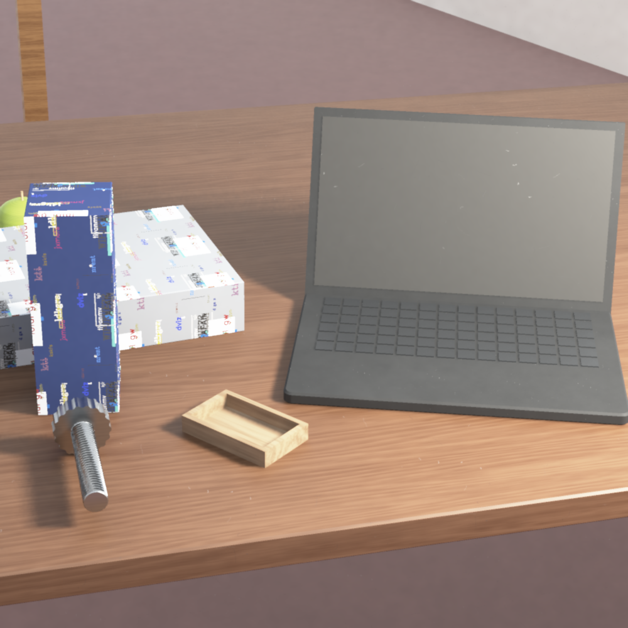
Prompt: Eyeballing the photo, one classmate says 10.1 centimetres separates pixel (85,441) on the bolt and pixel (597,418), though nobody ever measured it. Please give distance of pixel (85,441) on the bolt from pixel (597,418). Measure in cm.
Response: 44.5

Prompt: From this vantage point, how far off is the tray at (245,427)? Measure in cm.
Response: 126.8

